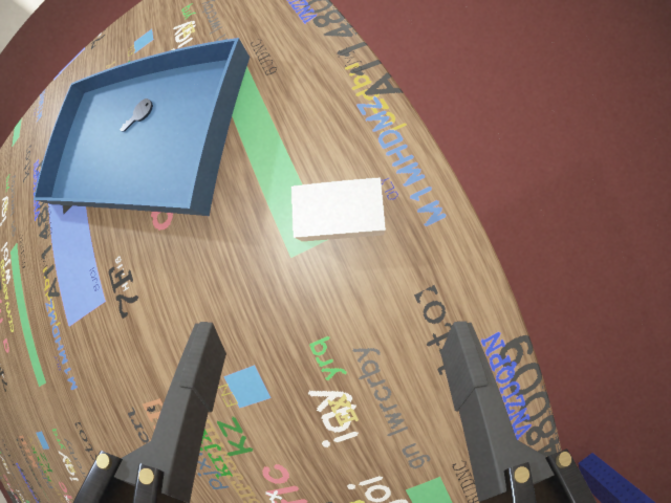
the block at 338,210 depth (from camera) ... 18.4 centimeters.
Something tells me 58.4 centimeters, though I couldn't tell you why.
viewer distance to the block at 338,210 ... 18.4 centimeters.
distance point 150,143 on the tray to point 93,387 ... 24.9 centimeters.
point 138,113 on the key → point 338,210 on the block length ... 22.6 centimeters.
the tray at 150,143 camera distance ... 23.1 centimeters.
